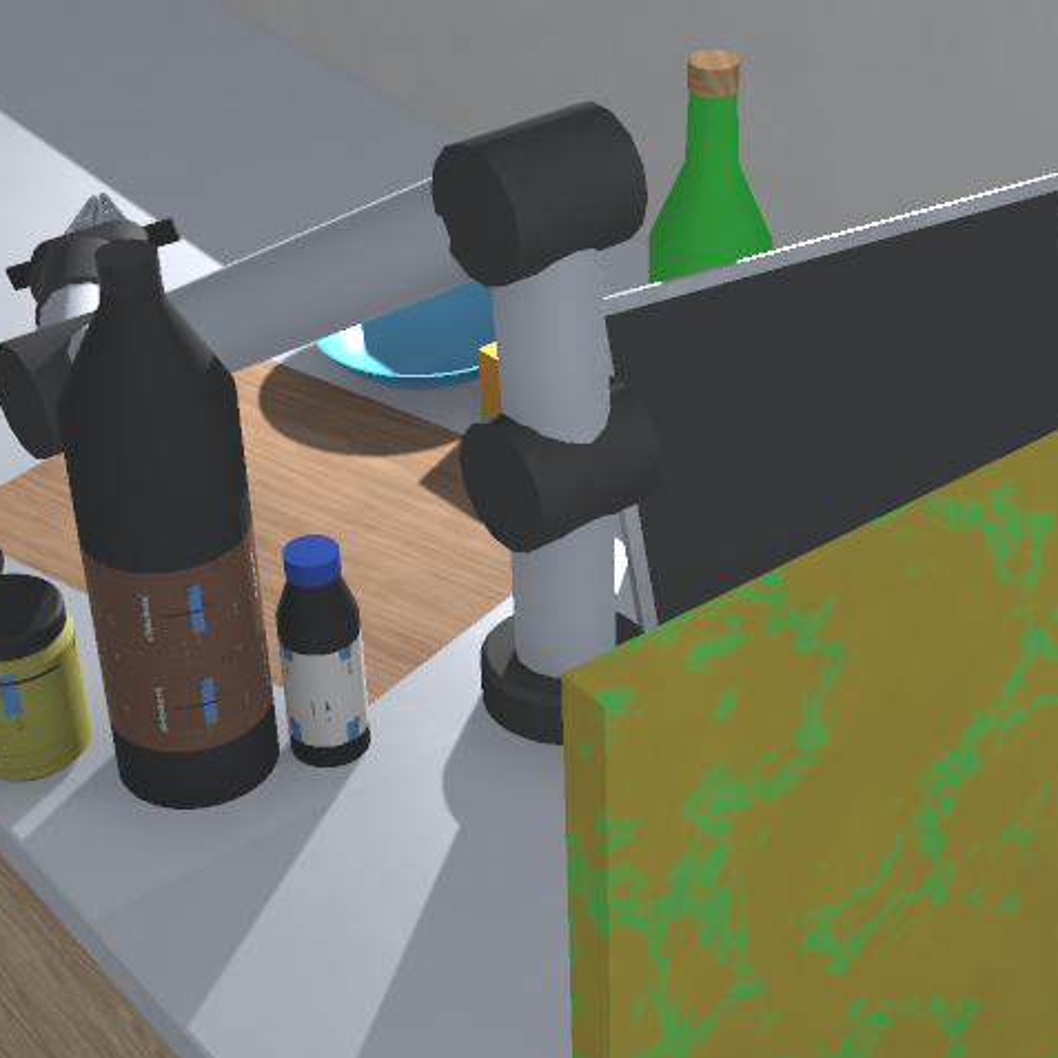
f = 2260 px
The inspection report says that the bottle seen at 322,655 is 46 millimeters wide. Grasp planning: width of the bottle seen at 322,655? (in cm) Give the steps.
Real size ≈ 4.6 cm, as given
So the width is 4.6 cm.
